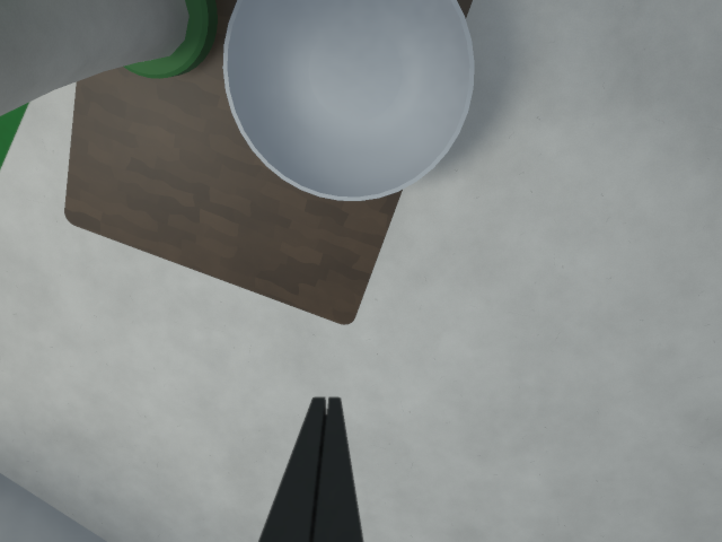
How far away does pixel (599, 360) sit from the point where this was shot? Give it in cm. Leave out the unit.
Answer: 47.5
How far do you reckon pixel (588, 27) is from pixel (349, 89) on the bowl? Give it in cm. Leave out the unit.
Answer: 16.6
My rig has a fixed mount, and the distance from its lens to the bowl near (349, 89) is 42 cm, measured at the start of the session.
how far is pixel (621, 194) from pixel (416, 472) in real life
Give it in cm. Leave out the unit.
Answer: 31.9
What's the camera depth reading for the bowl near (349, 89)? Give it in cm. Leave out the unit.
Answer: 42
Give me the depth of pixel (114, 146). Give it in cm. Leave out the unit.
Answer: 47.3
